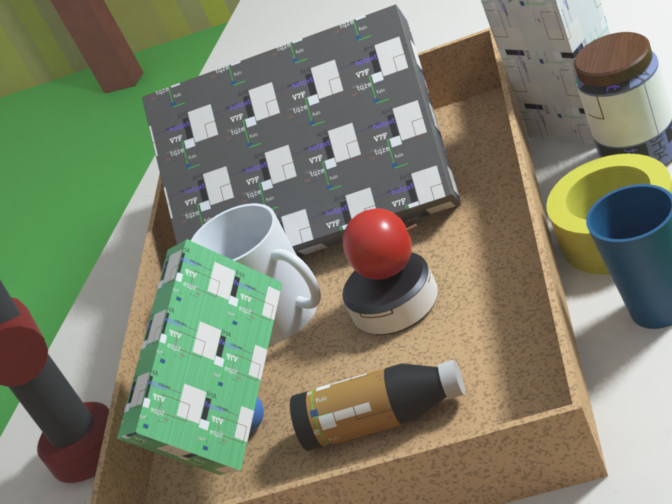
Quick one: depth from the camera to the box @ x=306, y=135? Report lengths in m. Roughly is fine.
1.24

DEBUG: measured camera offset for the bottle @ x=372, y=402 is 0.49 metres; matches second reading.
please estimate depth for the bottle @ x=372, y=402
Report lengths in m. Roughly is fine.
0.49

